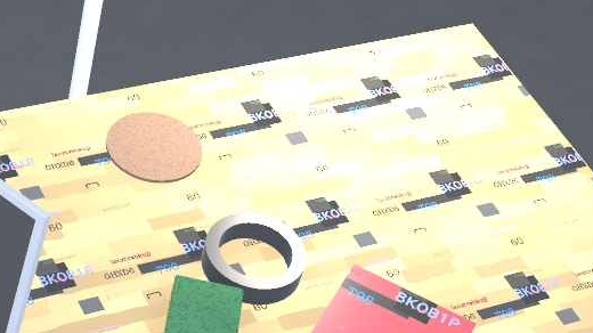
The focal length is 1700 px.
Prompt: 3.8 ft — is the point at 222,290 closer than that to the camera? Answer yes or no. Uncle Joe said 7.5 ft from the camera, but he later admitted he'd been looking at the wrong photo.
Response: no

